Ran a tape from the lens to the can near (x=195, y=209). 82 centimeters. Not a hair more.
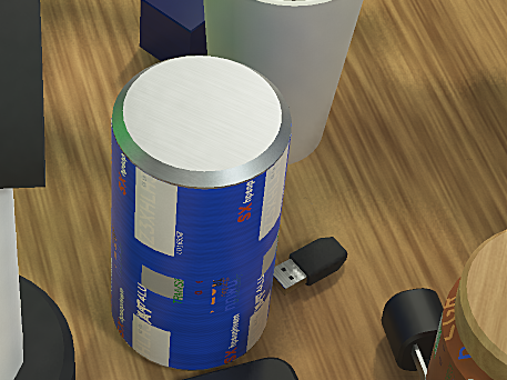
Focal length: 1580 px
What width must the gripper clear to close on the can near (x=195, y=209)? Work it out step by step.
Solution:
Distance from the camera ≈ 82.0 cm (from the question)
Endpoints: (111, 213), (280, 213)
Size in pixels = 280 - 111 = 169 px
Actual size = distance from the camera × size in pixels / focal length = 82.0 × 169 / 1580 = 8.8 cm
